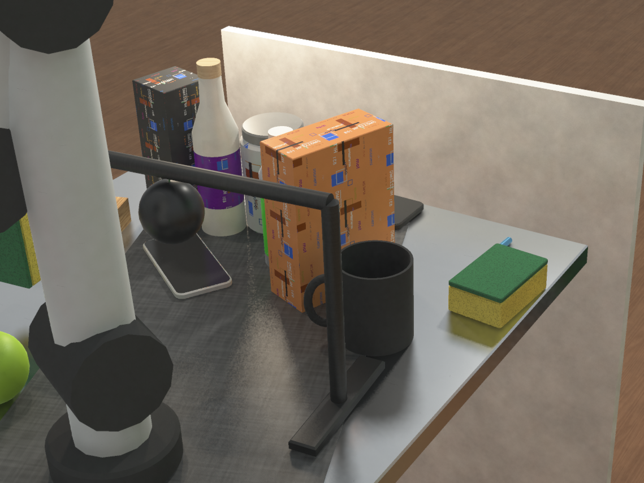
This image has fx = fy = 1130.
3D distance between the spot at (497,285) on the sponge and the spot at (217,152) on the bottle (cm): 40
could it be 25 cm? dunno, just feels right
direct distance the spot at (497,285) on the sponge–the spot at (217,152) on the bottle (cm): 40
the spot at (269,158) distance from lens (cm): 126
